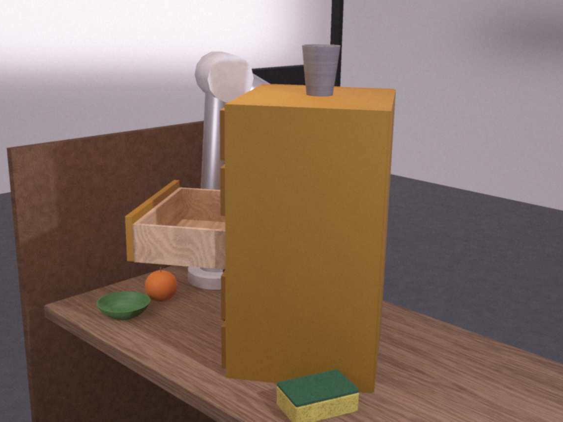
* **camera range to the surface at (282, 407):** 1.17 metres.
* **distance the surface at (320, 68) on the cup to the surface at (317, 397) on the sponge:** 0.54 metres.
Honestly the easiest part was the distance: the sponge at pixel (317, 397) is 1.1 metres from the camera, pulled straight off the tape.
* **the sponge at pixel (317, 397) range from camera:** 1.1 metres.
